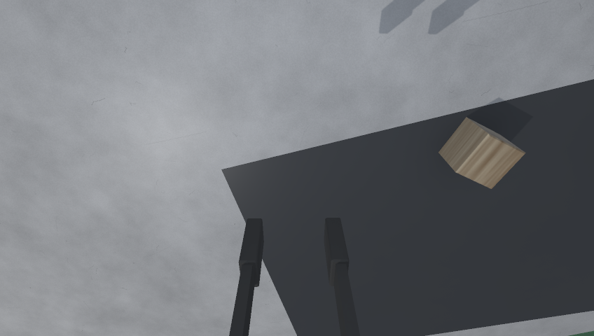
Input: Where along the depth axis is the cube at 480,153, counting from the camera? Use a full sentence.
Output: Relative to the camera, the cube at 480,153 sits at a depth of 0.213m.
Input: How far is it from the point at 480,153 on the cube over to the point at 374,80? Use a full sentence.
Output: In the real scene, the point at 480,153 on the cube and the point at 374,80 are separated by 0.089m, point to point.
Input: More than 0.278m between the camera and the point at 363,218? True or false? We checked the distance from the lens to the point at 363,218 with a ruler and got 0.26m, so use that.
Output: false
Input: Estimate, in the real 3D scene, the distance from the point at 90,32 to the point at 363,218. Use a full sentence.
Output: Taking depth into account, the point at 90,32 and the point at 363,218 are 0.233m apart.
